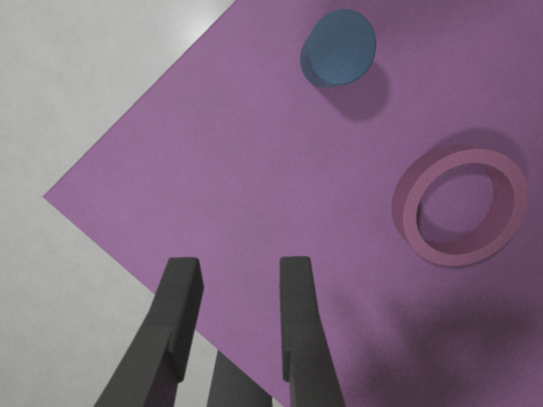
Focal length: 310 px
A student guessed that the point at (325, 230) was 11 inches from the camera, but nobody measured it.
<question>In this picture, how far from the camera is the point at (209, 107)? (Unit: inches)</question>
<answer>9.4 inches.</answer>
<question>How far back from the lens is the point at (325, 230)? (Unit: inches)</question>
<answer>10.7 inches.</answer>
